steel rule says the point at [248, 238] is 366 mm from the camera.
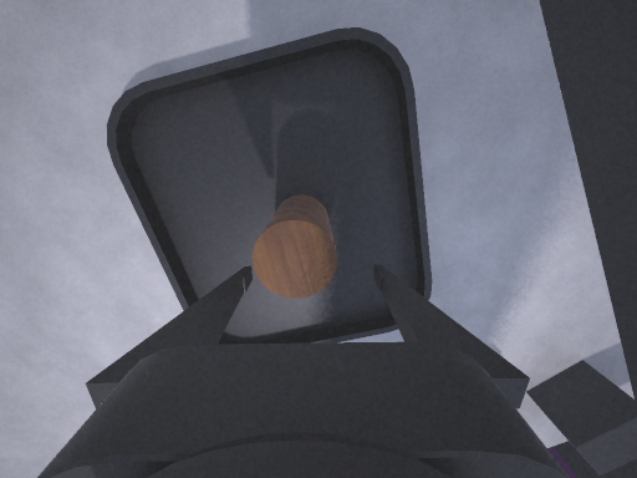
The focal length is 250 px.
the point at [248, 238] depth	366 mm
